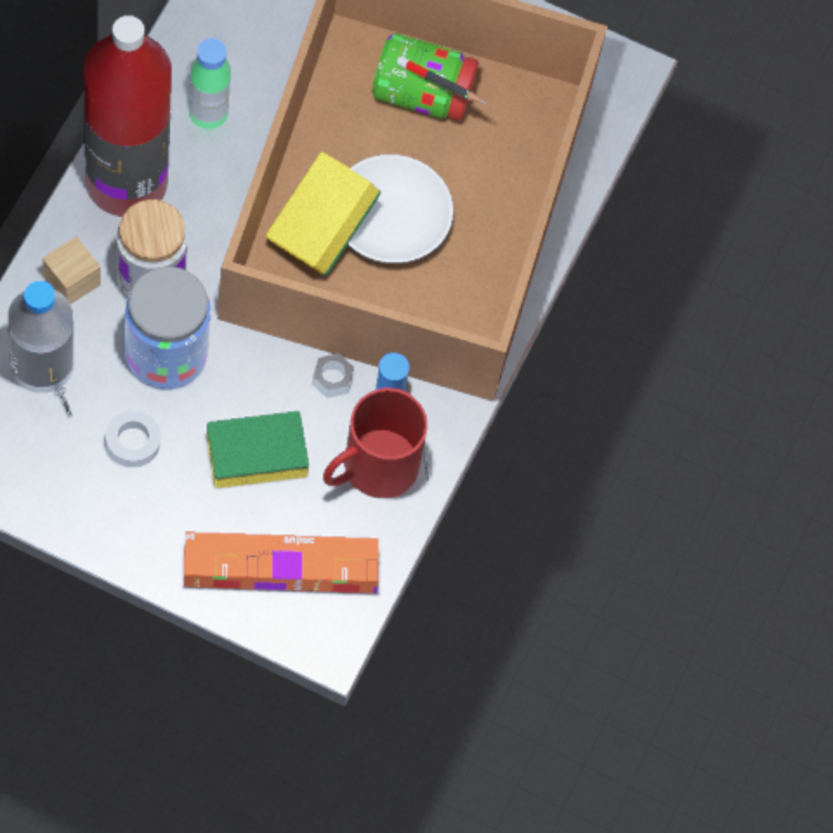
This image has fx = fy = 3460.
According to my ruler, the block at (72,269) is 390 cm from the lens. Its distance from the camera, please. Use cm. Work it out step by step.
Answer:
Depth ≈ 390.0 cm (from the question)
No estimate is needed, so the answer is 390.0 cm.
